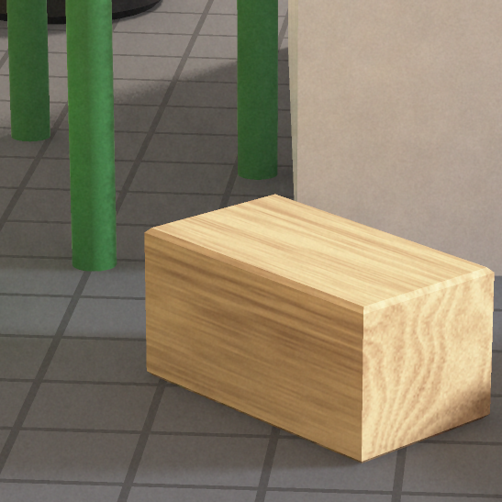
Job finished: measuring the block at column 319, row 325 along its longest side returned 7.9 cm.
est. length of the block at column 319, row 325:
7.9 cm
